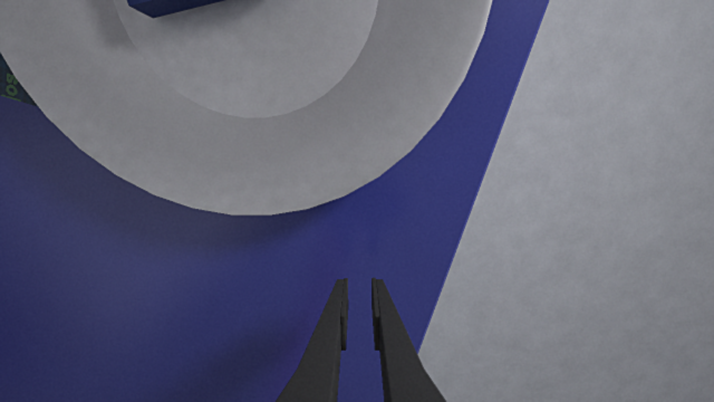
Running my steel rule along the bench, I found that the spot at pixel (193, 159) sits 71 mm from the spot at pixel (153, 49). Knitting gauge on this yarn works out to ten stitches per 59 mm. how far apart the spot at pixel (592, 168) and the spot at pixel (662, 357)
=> 975 mm
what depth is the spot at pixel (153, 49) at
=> 184 mm
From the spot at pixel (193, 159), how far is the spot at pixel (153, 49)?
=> 71 mm
